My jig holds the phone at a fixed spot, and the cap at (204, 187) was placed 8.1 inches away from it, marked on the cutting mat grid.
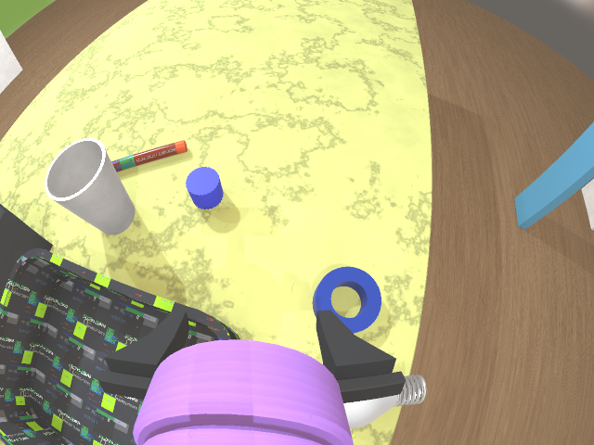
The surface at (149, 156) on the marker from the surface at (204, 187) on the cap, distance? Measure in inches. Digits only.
3
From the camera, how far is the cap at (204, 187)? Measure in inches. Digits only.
8.1
